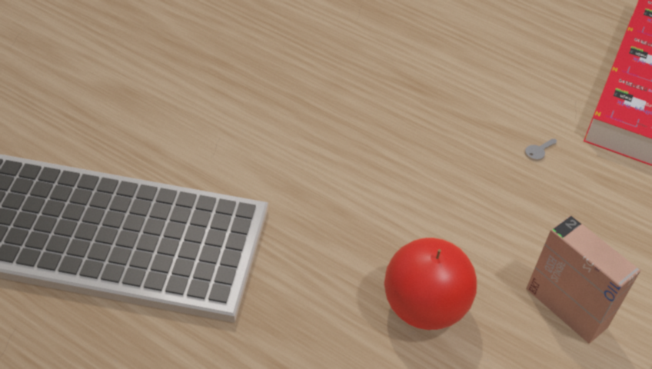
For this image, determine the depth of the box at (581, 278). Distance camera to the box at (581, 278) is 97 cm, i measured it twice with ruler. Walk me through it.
Distance = 97.0 cm, as given
No estimate is needed, so the answer is 97.0 cm.
